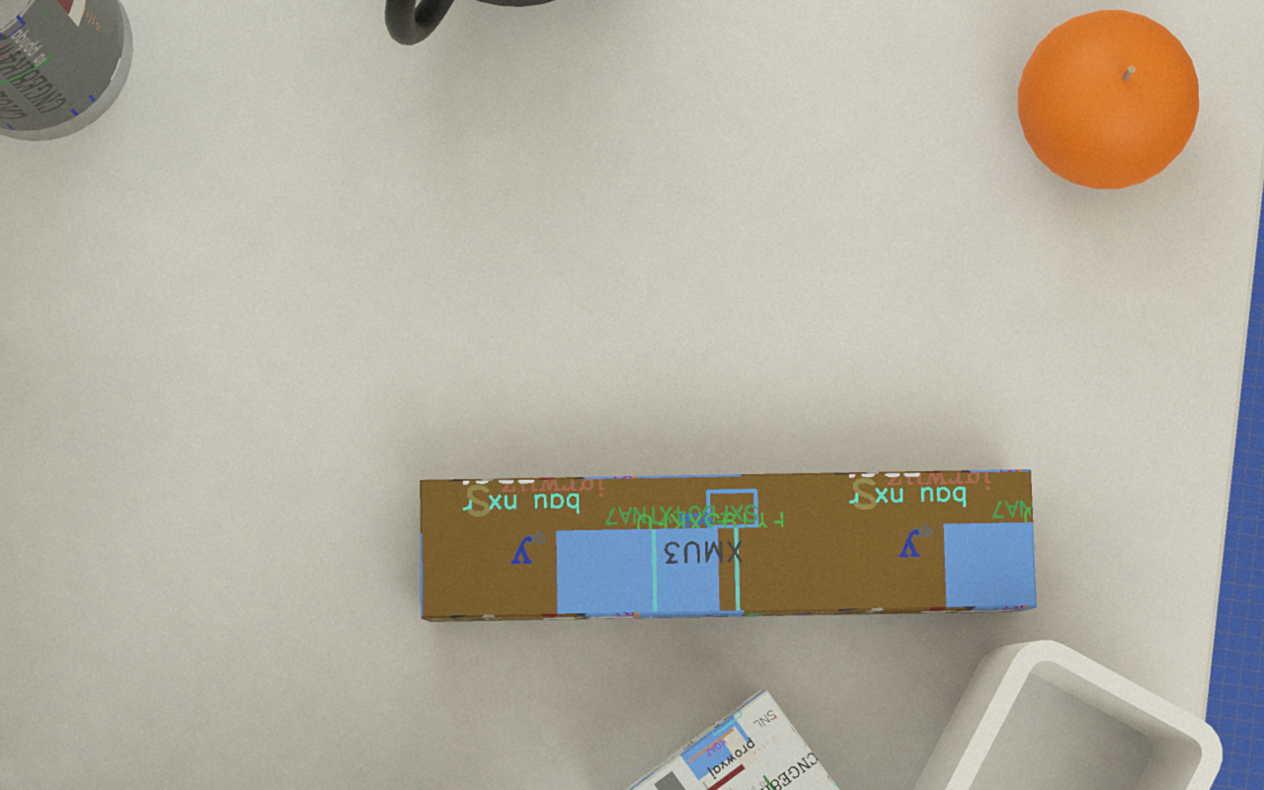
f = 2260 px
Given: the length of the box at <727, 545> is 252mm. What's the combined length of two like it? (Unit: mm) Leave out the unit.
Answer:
504
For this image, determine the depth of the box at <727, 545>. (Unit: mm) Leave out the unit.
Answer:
929
